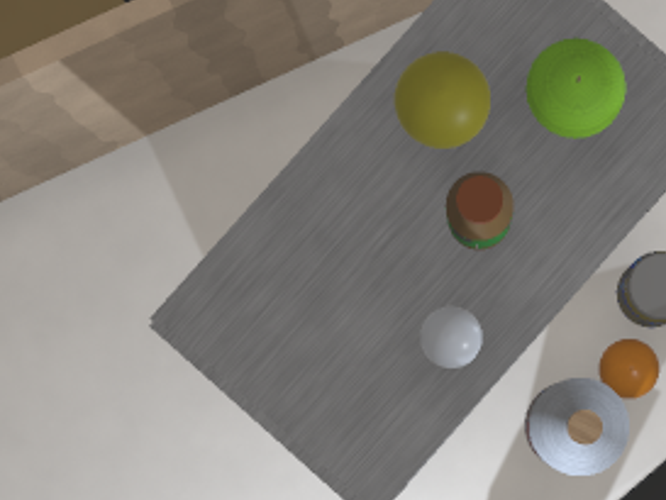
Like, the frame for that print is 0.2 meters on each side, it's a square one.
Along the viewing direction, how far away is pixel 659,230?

Around 1.99 meters.

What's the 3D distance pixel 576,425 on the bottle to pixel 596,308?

Around 0.33 meters.

